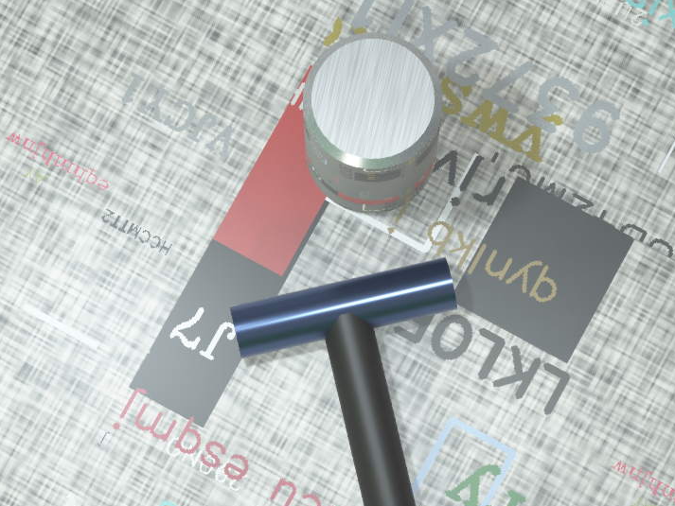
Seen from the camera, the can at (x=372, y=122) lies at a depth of 1.63 metres.
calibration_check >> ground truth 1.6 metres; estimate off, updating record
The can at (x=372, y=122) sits 1.6 metres from the camera.
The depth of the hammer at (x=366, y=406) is 1.67 metres.
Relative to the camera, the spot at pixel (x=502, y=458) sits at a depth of 1.69 metres.
